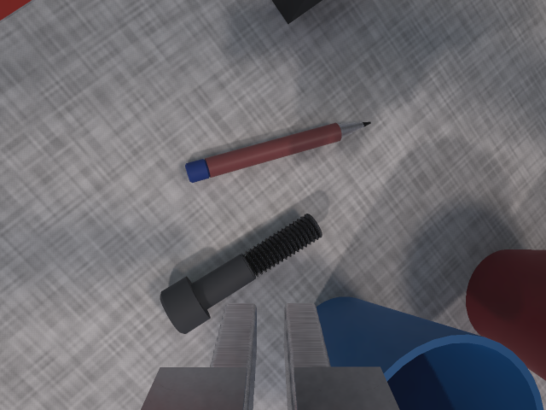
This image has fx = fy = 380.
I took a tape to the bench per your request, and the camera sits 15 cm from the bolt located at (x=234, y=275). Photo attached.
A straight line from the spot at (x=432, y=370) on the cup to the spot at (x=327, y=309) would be 4.7 cm long.
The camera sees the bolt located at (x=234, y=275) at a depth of 15 cm.
